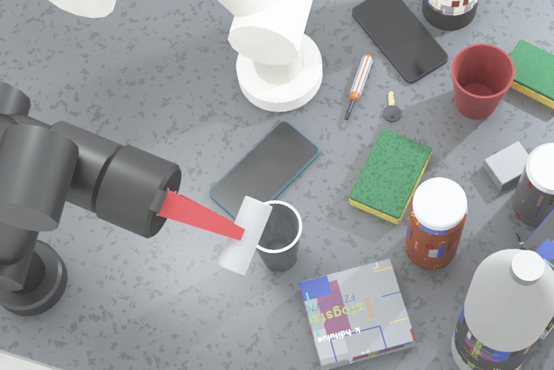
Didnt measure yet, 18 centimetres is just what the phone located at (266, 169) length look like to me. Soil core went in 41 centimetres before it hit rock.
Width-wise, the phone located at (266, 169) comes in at 7 centimetres.
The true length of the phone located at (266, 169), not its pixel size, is 15 centimetres.
